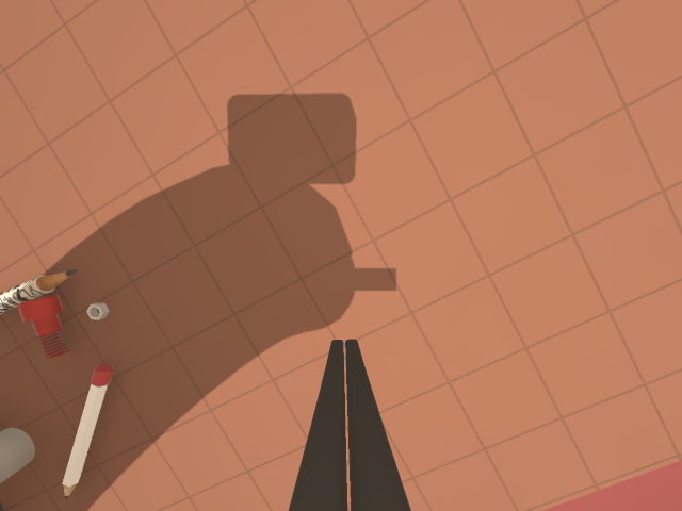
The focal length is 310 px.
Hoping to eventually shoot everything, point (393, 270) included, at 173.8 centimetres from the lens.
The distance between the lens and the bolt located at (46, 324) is 18.6 centimetres.
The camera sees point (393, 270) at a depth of 17.7 centimetres.
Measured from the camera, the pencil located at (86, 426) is 19.8 centimetres away.
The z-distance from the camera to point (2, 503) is 22.4 centimetres.
